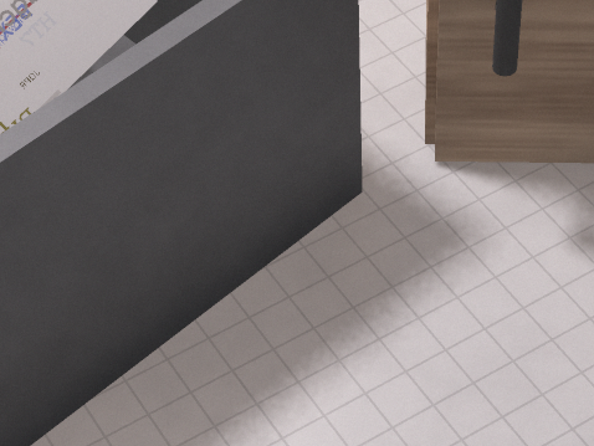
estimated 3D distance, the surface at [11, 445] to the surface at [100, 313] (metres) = 0.07
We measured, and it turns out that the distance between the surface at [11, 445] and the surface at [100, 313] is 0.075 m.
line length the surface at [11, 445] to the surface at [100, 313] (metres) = 0.075
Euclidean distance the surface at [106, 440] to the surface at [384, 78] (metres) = 0.272
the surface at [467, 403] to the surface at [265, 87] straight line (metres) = 0.178
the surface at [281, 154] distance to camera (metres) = 0.827
